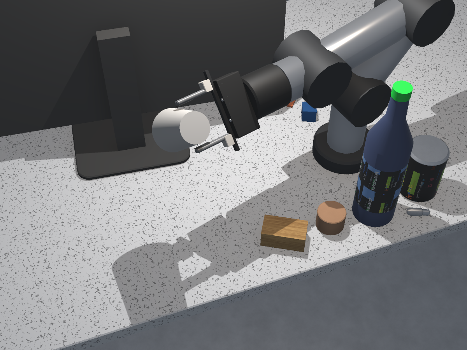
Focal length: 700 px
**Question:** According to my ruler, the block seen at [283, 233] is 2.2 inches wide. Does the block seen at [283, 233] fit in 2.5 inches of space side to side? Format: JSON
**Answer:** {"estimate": true}

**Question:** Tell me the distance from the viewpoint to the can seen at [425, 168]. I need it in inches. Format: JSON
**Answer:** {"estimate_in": 34.8}

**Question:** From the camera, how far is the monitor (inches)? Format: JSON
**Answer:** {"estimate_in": 34.8}

